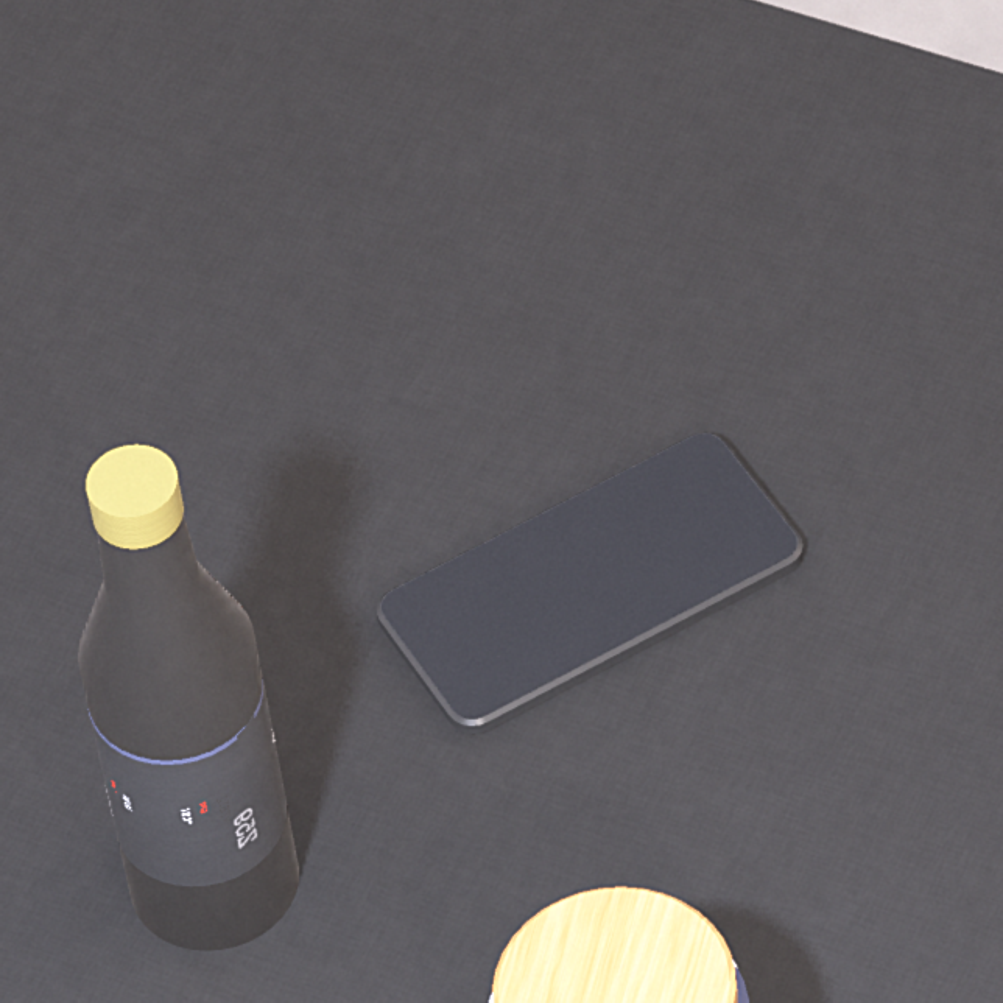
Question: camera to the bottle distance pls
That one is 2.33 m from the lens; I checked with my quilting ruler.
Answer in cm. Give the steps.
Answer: Distance ~ 233.0 cm, as given
No estimate is needed, so the answer is 233.0 cm.
